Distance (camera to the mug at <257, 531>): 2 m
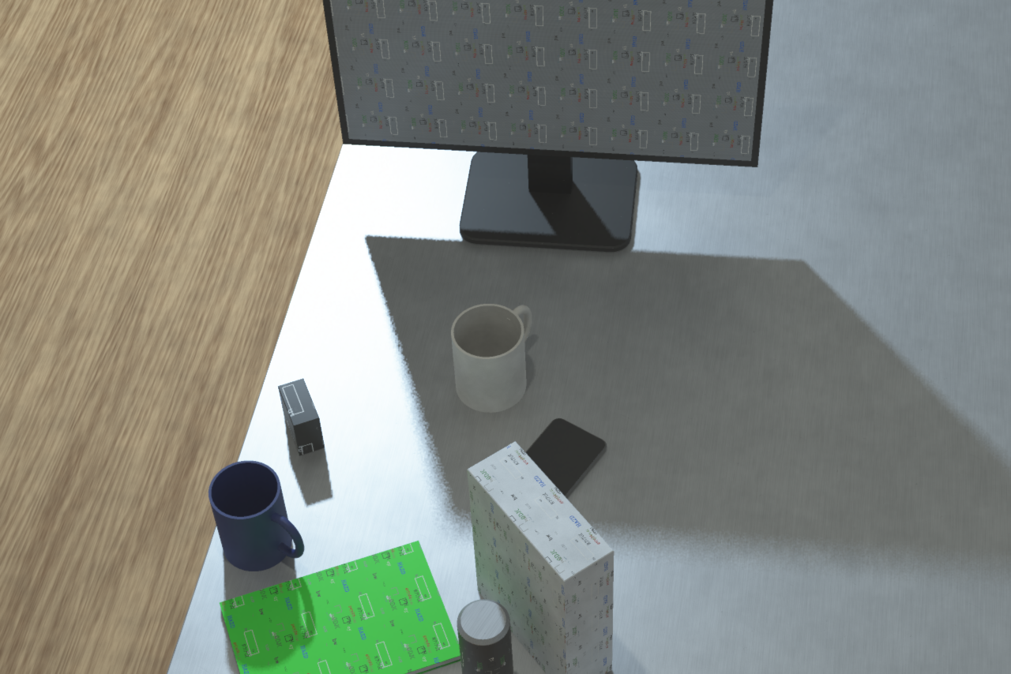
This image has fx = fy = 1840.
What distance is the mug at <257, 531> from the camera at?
2 m

